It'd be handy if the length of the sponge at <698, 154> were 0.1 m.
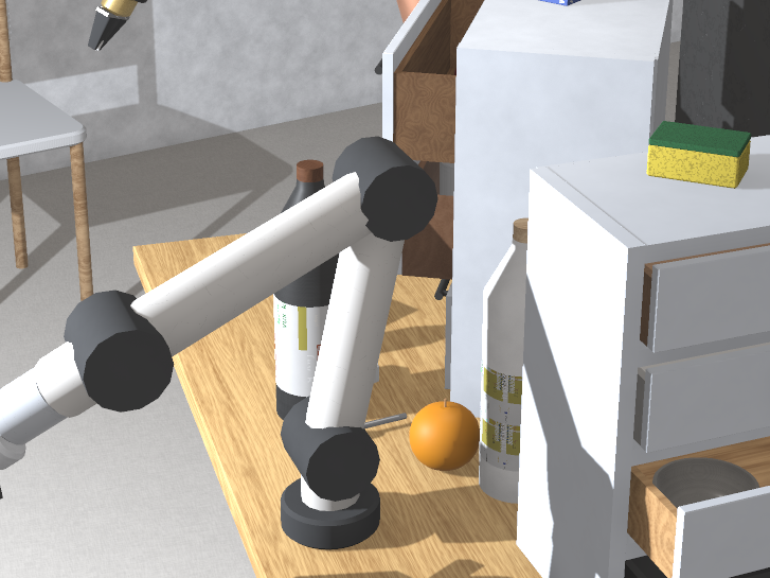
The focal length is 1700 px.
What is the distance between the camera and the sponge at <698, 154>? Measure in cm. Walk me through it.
True span ≈ 9.3 cm
Edge pixels: (648, 147), (748, 161)
Apparent span = sqrt((748 - 648)^2 + (161 - 147)^2) = 101 px
Depth = focal length * true span / apparent span = 1700 * 9.3 / 101 = 156.5 cm
